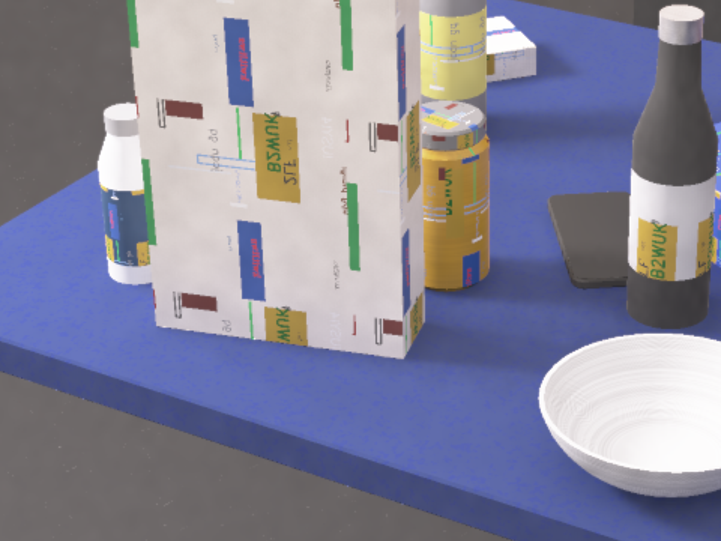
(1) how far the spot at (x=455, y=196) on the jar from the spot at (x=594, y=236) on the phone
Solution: Roughly 0.15 m.
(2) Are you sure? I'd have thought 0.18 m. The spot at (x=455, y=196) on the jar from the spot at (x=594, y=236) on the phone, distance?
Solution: Roughly 0.15 m.
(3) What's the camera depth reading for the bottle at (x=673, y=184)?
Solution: Roughly 1.39 m.
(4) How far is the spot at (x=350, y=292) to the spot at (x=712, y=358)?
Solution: Roughly 0.25 m.
